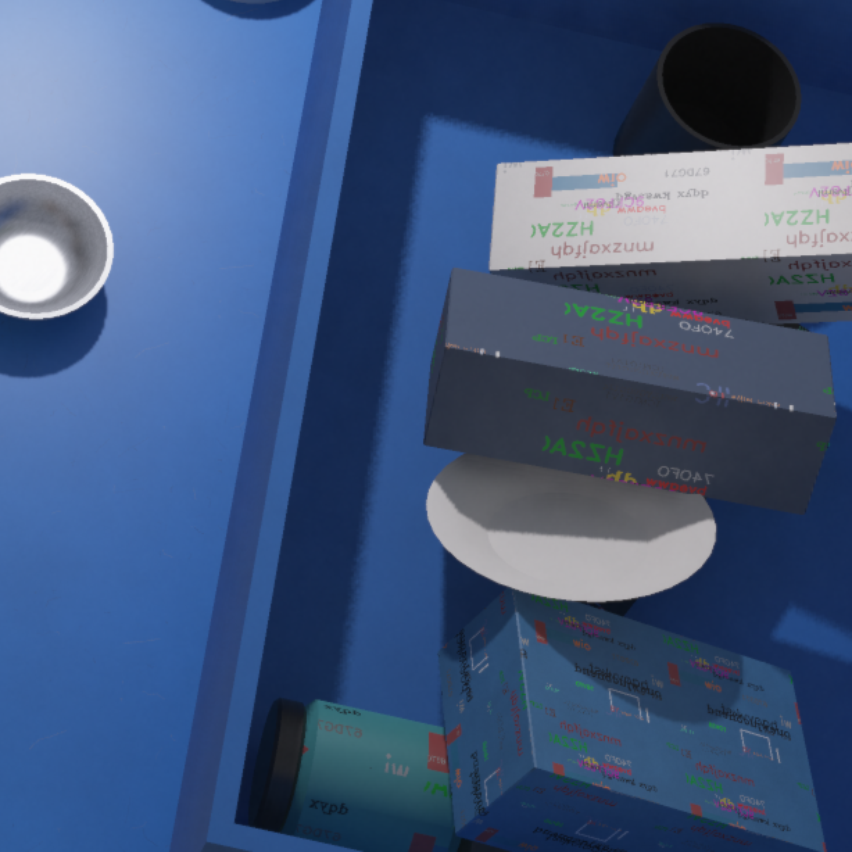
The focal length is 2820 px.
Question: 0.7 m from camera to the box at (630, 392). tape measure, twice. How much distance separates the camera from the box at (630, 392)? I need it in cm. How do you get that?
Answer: Distance = 70.0 cm, as given
Answer: 70.0 cm
